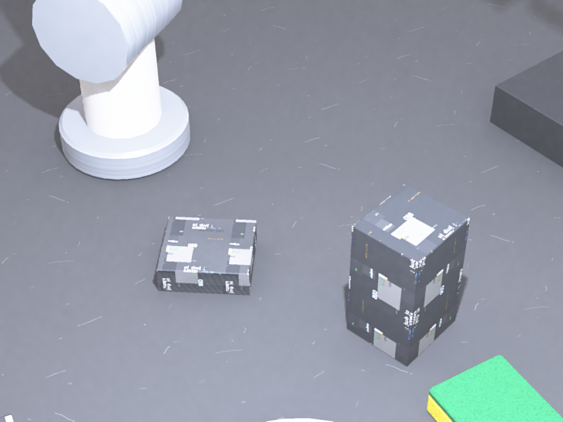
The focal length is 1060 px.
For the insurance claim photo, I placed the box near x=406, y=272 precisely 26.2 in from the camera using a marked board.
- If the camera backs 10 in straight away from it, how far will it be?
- 36.2 in.
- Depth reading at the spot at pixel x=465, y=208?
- 33 in.
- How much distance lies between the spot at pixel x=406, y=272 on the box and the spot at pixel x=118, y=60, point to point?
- 11 in.
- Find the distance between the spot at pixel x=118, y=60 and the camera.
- 31.1 in.
